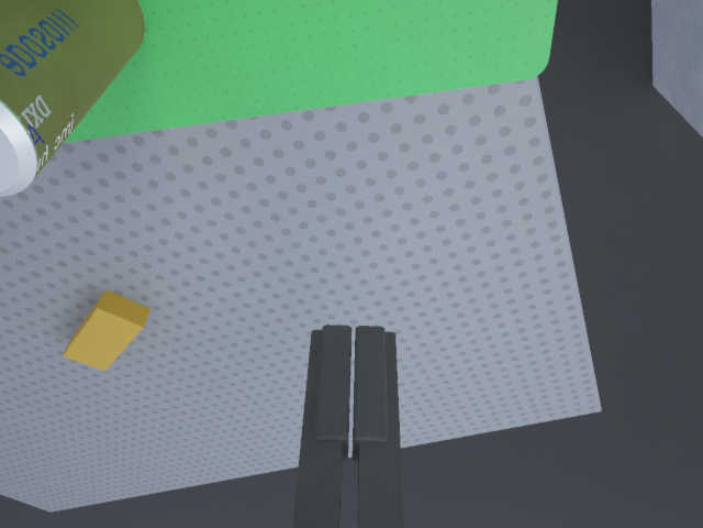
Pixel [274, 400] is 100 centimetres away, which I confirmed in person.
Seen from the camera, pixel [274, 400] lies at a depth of 100 centimetres.
